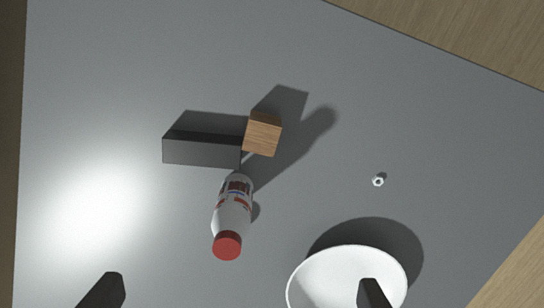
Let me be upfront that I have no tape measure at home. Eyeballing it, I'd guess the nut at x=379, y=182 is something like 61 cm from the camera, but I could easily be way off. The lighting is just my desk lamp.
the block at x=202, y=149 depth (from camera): 38.7 cm.
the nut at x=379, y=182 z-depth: 44.1 cm.
